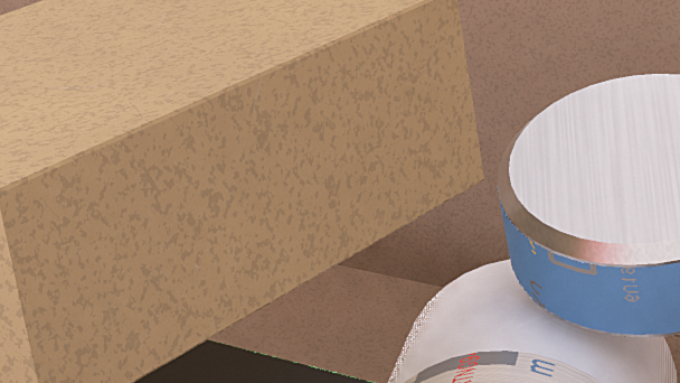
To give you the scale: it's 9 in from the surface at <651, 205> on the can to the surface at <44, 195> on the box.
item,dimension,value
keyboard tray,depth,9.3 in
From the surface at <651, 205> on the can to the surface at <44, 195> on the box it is 9 in.
